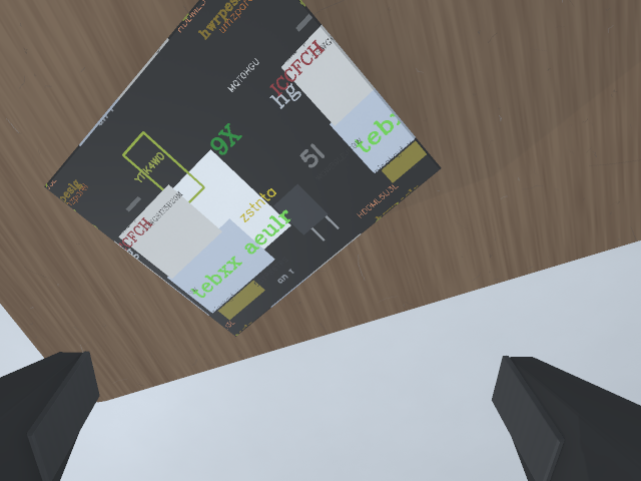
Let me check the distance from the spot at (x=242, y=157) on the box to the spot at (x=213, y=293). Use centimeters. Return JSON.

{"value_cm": 5.8}

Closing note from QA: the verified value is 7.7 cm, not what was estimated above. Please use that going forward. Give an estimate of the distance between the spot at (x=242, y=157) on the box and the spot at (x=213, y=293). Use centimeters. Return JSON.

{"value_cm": 7.7}

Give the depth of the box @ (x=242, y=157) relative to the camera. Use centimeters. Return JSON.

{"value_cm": 20.1}

